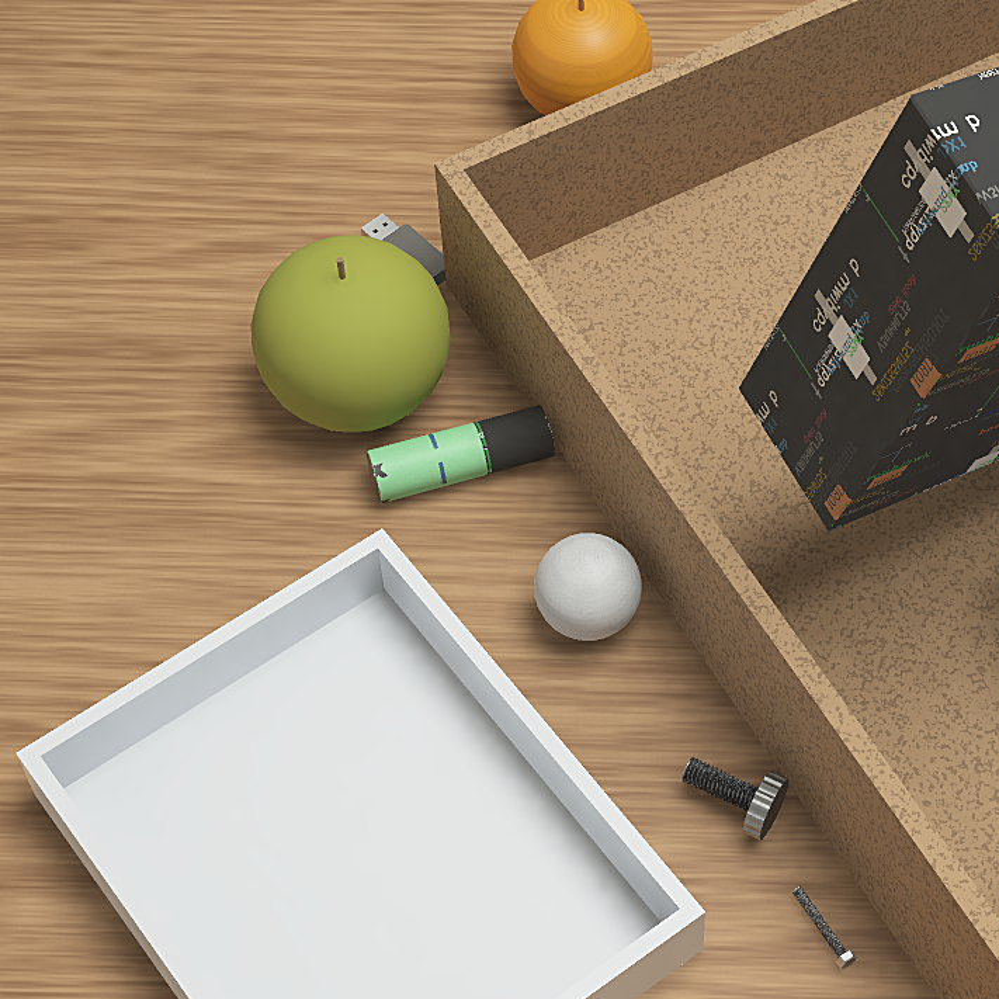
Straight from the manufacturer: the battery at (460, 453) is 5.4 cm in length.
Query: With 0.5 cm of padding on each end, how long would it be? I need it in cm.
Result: 6.4
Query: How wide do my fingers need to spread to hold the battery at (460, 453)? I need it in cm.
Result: 1.5
